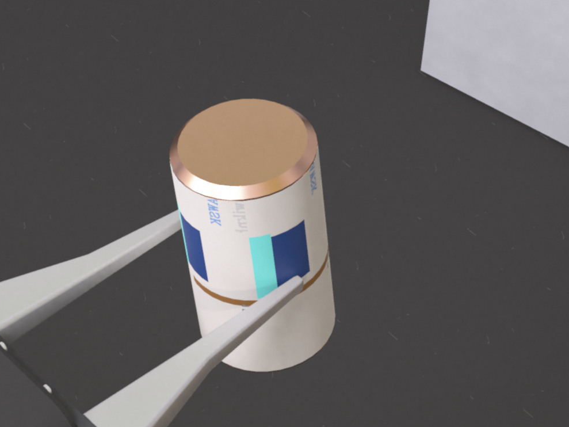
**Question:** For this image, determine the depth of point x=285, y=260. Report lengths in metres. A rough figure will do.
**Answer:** Its depth is about 0.8 m.

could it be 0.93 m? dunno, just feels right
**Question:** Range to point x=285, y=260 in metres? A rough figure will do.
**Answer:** Looks like 0.8 m.

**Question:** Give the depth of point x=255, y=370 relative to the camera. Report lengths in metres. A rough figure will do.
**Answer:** Roughly 0.84 m from the viewpoint.

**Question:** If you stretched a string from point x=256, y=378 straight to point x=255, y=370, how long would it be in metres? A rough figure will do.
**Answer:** Roughly 0.94 m.

